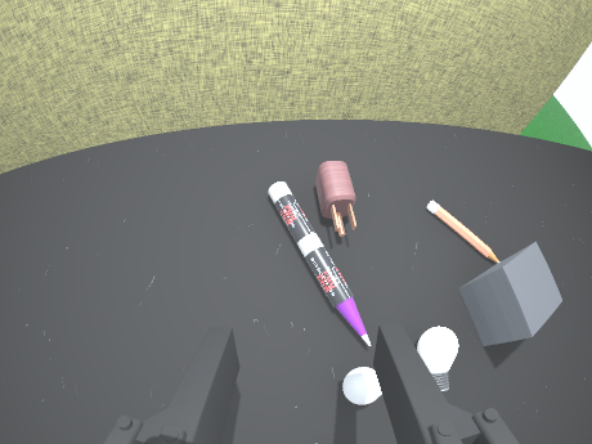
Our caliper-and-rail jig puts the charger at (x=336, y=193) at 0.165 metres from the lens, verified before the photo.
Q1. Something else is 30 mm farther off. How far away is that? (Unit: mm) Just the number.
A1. 195

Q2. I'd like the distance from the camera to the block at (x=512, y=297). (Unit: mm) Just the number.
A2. 123

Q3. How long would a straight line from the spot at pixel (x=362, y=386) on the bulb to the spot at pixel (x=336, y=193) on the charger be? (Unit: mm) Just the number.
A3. 112

